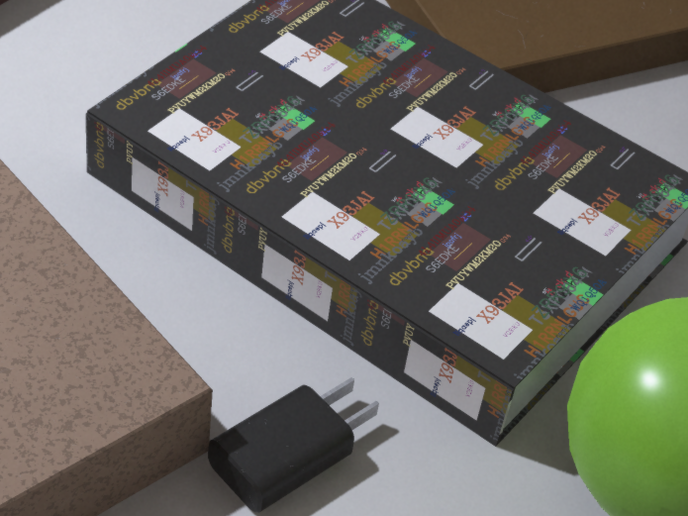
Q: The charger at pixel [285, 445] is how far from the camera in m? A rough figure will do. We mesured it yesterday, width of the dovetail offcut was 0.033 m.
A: Roughly 0.51 m from the viewpoint.
